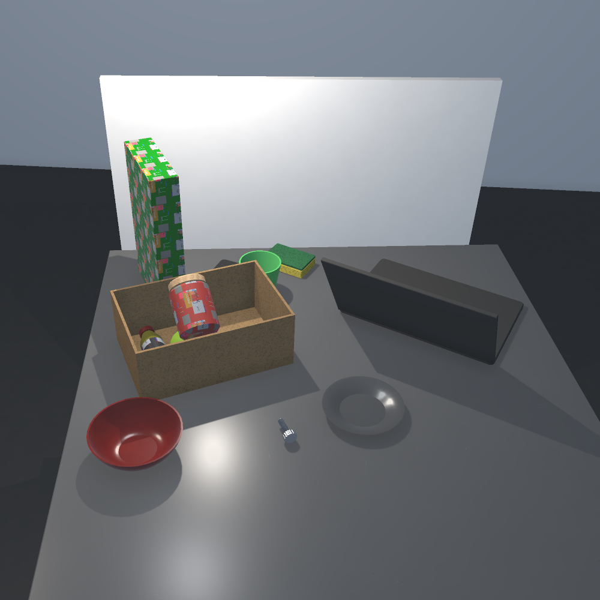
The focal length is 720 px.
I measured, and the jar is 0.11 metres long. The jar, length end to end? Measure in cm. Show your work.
Physical size = 11.0 cm (from the question)
No estimate is needed, so the answer is 11.0 cm.
